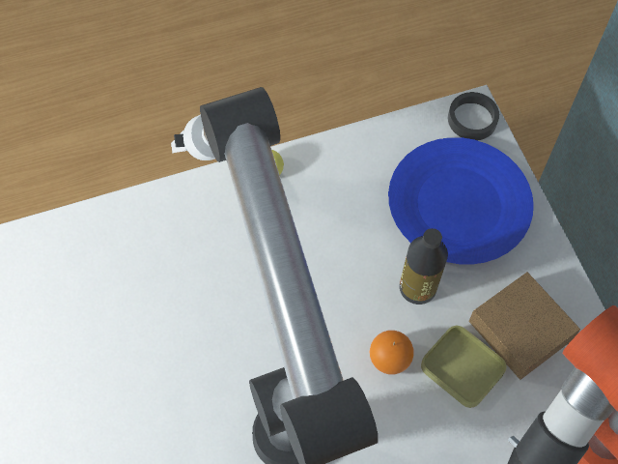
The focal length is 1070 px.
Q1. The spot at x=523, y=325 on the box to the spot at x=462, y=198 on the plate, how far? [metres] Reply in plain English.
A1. I get 0.28 meters.

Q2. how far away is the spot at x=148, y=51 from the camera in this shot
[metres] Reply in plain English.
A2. It's roughly 2.95 meters from the lens.

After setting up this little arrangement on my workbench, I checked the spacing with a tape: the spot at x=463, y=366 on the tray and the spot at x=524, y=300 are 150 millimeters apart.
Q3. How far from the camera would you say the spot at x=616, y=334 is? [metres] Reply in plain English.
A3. That's 1.21 meters.

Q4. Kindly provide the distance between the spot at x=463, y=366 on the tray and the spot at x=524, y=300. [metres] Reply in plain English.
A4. I get 0.15 meters.

